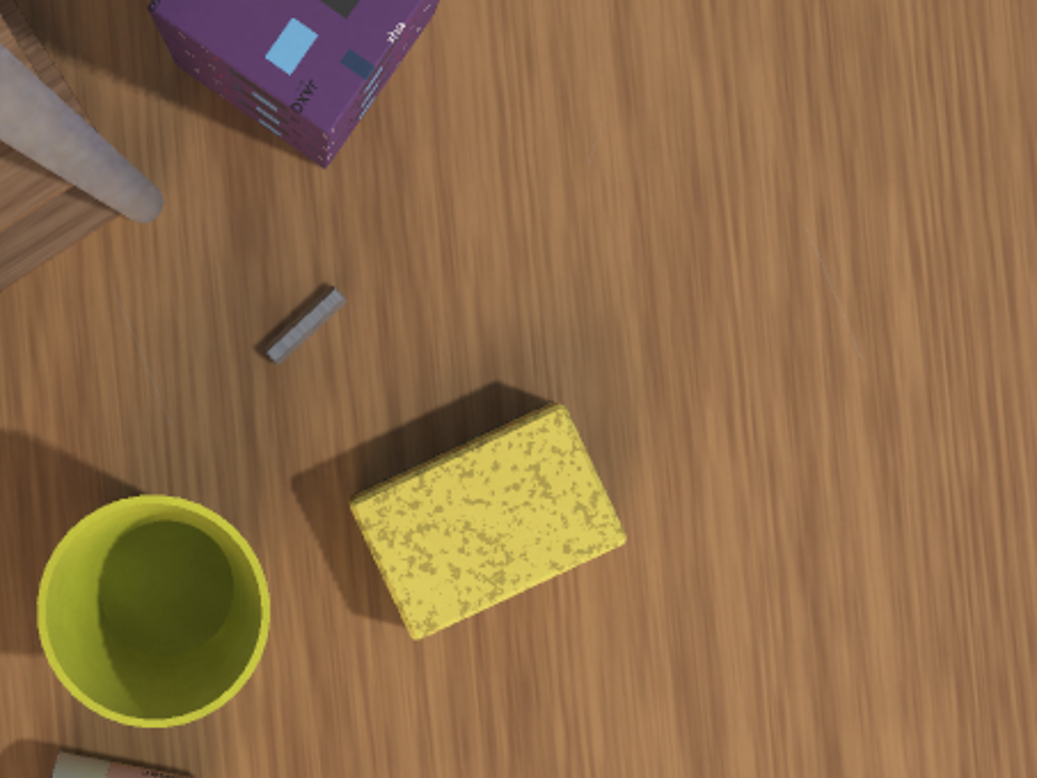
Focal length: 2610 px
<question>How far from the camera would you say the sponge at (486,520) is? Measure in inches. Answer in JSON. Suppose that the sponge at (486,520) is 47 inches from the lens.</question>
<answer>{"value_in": 47}</answer>
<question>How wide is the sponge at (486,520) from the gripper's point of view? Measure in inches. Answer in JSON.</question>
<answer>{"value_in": 2.9}</answer>
